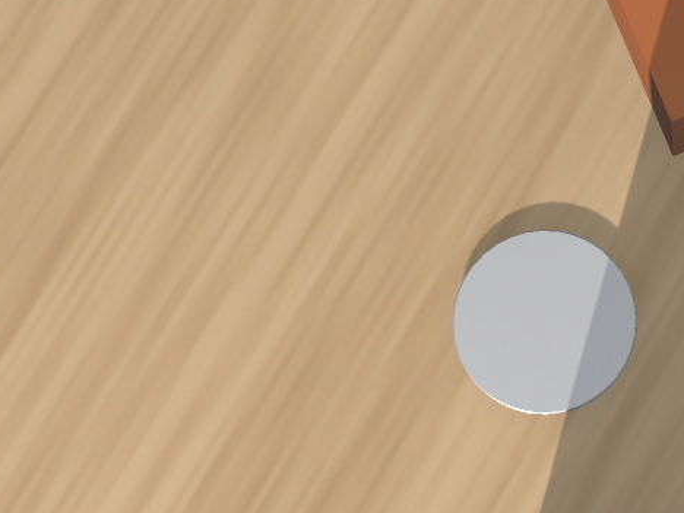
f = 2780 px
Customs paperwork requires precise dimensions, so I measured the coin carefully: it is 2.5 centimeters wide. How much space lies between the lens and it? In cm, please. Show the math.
Actual size = 2.5 cm, as given
Endpoints: (479, 387), (609, 257)
Size in the image = √((609 − 479)² + (387 − 257)²) = 184 px
Distance = focal length × actual size / size in the image = 2780 × 2.5 / 184 = 37.8 cm
